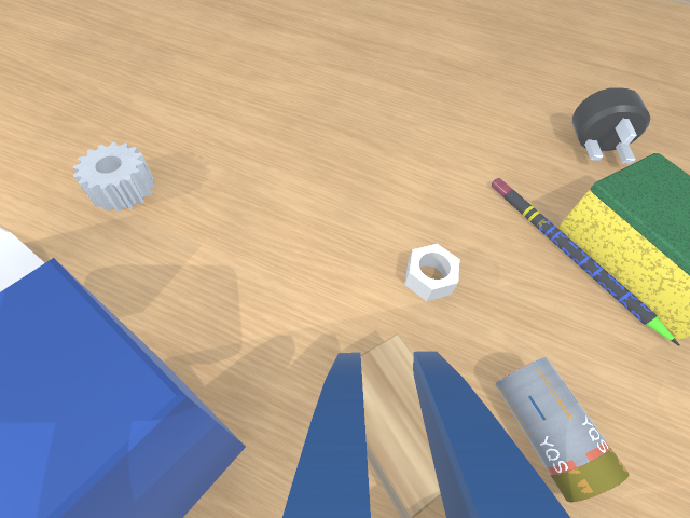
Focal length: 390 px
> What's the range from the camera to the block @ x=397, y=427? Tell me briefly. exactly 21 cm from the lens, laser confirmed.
Depth: 21 cm.
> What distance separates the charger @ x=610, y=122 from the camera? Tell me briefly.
35.6 cm from the camera.
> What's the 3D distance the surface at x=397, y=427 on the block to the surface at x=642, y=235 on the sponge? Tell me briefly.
I get 21.7 cm.
